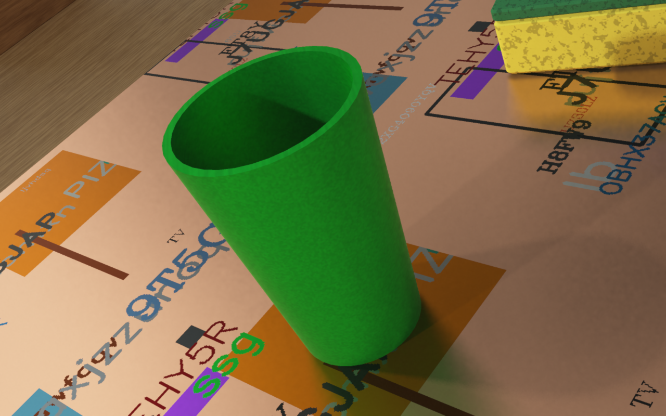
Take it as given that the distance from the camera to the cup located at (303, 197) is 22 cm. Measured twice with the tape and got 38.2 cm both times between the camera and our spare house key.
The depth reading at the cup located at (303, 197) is 22 cm.
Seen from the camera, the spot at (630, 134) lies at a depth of 30.7 cm.
